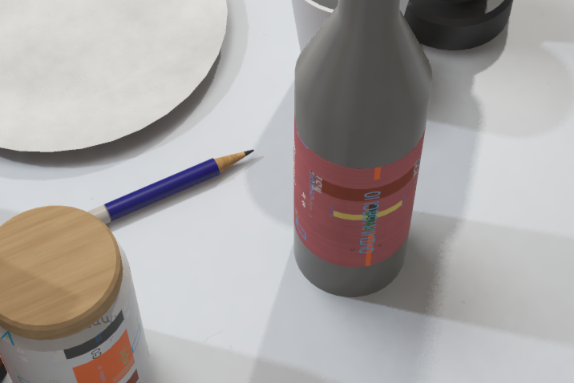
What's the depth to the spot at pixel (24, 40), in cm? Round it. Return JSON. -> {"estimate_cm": 91}
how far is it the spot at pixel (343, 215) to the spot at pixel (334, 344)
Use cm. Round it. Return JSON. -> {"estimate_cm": 11}
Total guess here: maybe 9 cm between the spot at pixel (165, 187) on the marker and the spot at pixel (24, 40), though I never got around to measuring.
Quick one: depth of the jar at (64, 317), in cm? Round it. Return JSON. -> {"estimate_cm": 62}
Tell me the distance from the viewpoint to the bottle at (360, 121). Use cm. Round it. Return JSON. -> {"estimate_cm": 63}
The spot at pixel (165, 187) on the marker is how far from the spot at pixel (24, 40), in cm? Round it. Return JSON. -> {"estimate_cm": 18}
